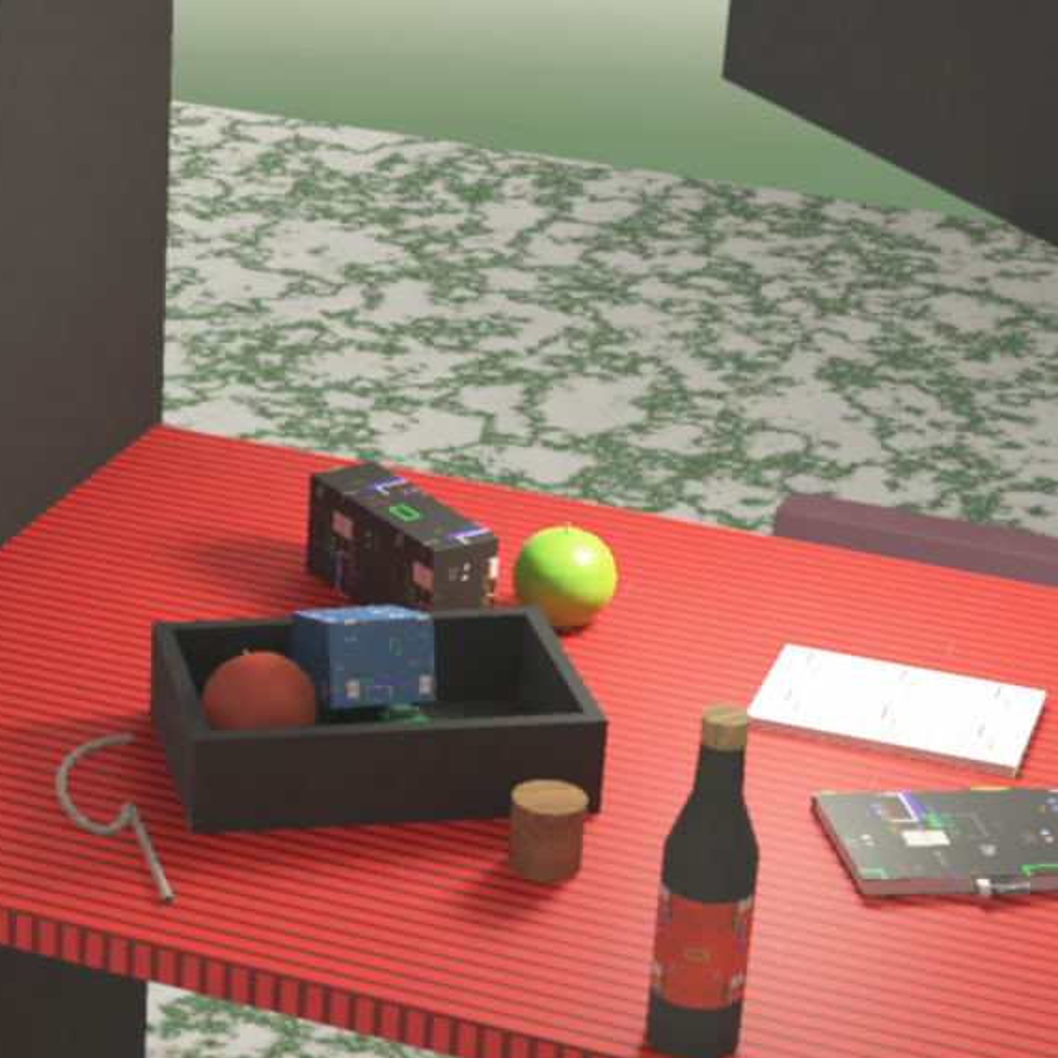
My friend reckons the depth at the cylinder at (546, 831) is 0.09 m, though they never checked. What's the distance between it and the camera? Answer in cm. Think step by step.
True size ≈ 7.0 cm
Edges: (543, 882), (551, 781)
Size in the image = √((551 − 543)² + (882 − 781)²) = 101 px
Focal length ≈ 3400 px
Distance from the camera = focal length × true size ÷ size in the image = 3400 × 7.0 ÷ 101 = 235.6 cm
